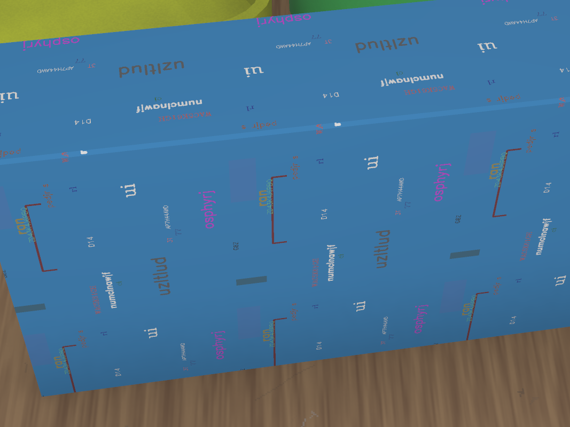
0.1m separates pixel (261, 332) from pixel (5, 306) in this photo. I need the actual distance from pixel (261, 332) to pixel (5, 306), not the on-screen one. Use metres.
0.1

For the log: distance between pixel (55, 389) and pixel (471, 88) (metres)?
0.17

